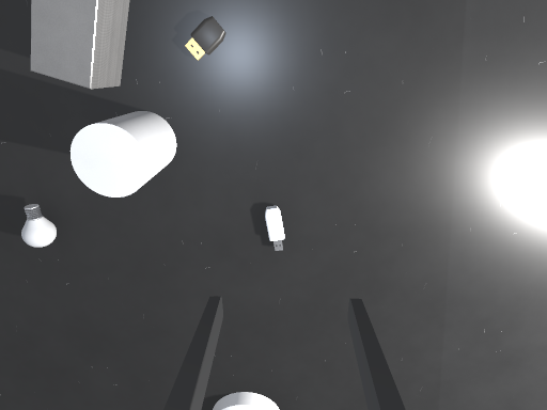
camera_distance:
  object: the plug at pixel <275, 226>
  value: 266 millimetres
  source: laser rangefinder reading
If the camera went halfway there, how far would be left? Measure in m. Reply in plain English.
Going by the figure you gave, it's 0.133 m.
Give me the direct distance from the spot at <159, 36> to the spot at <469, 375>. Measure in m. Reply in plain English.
It comes to 0.417 m.
